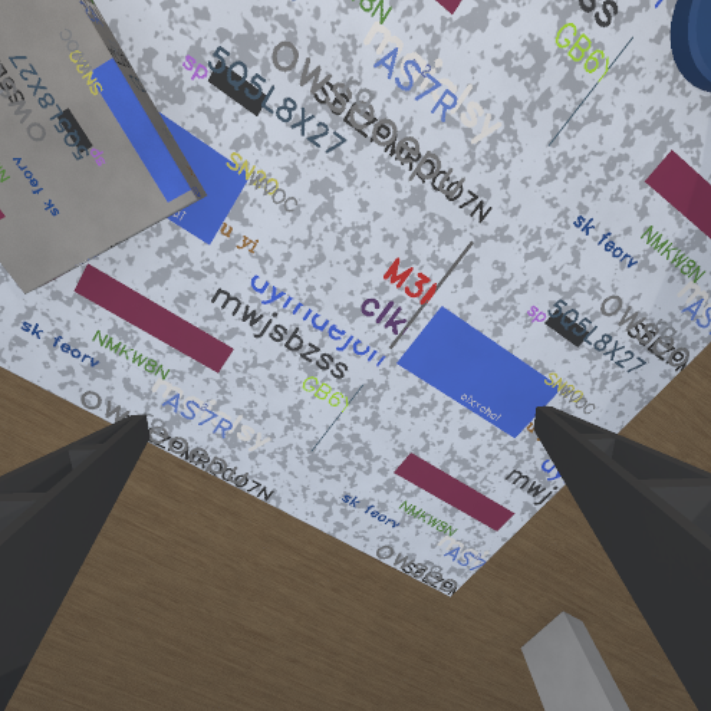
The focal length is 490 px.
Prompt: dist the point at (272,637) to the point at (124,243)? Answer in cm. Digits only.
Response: 149.5

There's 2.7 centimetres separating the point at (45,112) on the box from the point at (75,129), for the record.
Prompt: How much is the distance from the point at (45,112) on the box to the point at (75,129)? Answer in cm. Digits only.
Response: 2.7

